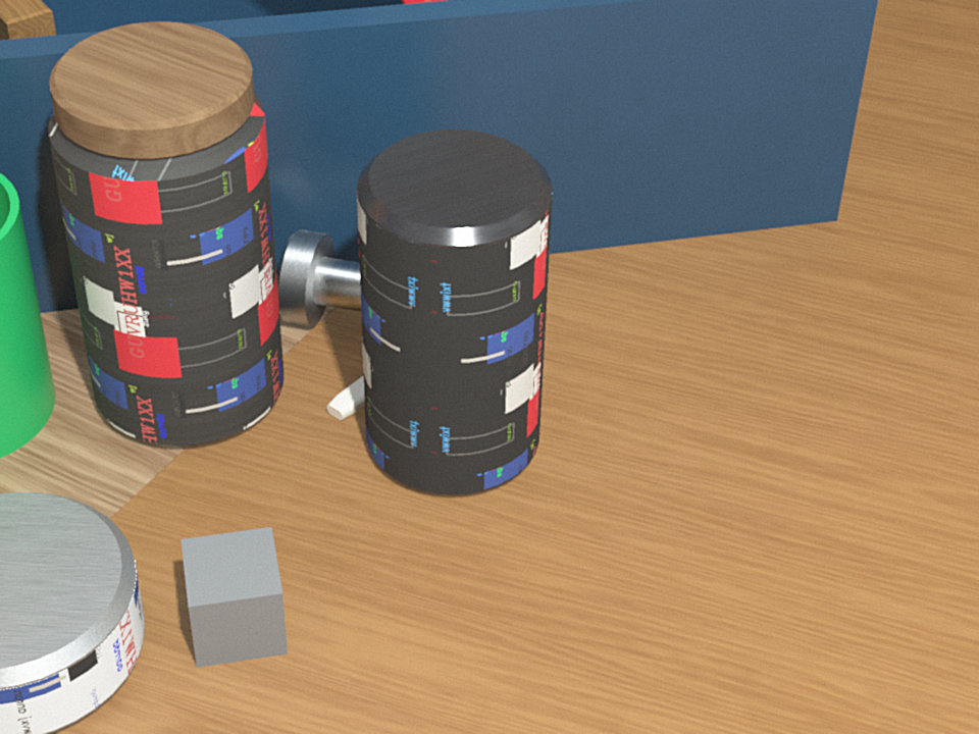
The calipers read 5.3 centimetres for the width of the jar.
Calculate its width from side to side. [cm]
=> 5.3
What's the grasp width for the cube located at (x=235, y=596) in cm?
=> 2.2
